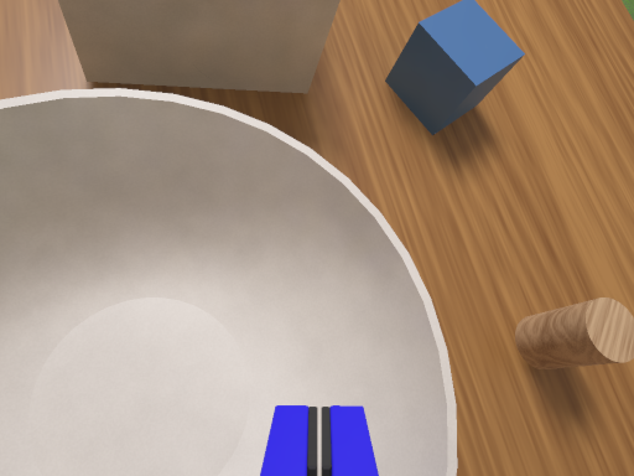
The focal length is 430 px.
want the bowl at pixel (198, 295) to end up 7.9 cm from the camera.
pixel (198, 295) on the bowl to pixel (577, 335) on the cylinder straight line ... 15.2 cm.
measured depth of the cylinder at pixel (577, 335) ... 17.1 cm.
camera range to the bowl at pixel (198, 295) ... 17.1 cm.
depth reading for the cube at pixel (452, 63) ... 20.2 cm.
